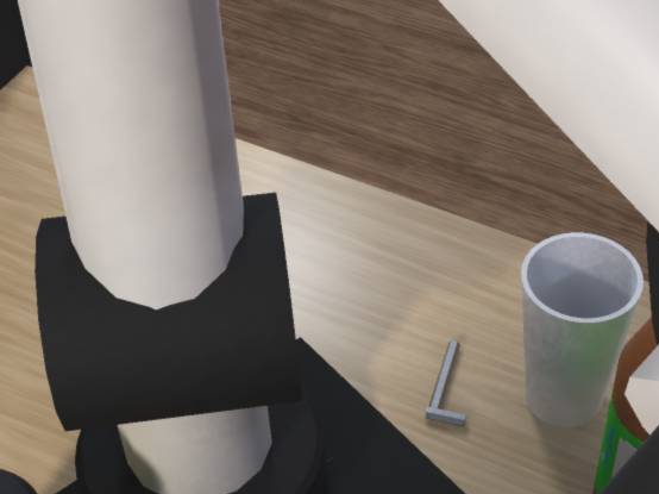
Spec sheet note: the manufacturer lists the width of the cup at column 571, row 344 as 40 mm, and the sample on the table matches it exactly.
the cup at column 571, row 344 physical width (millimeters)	40
